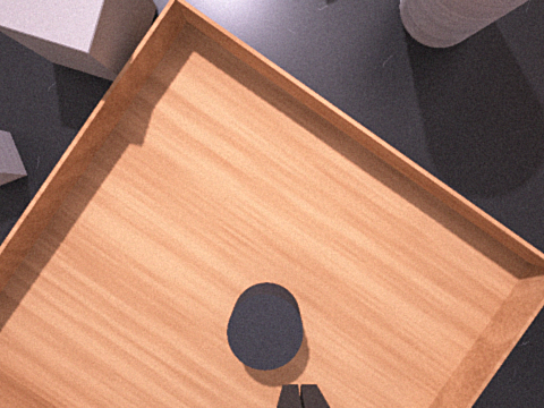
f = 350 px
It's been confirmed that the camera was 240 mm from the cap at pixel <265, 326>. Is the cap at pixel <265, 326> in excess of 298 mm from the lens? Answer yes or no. No.
